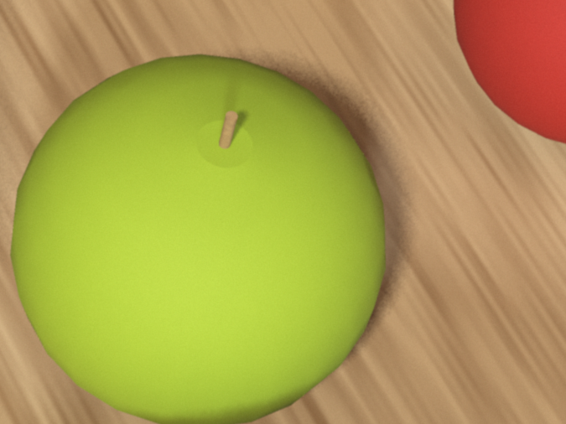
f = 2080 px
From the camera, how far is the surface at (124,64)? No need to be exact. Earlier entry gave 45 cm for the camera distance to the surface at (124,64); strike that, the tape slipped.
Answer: 54 cm or so.
